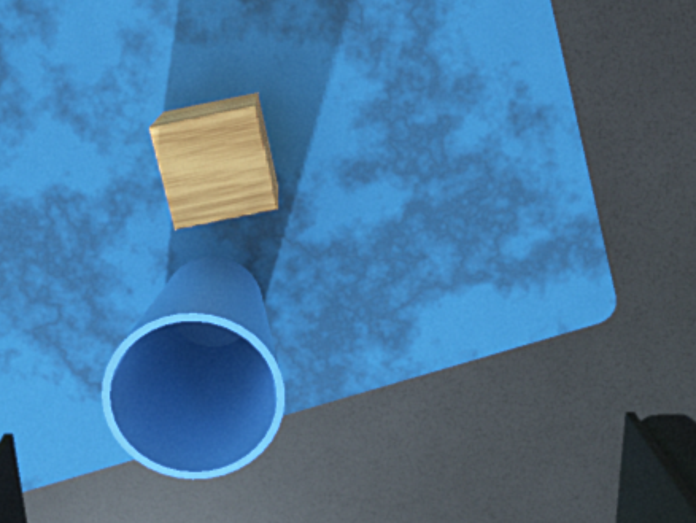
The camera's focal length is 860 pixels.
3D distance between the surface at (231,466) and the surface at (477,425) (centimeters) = 16
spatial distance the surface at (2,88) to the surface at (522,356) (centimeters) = 29
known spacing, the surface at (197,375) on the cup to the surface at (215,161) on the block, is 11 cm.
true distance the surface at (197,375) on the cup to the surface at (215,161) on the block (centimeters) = 11
